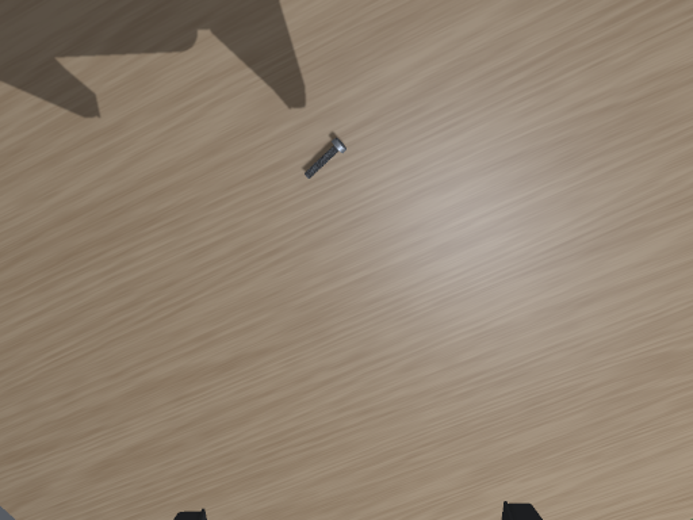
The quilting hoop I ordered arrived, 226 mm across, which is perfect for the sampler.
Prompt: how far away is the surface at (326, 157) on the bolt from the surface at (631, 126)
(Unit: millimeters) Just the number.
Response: 147

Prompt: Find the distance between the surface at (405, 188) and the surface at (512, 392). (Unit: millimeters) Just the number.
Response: 148

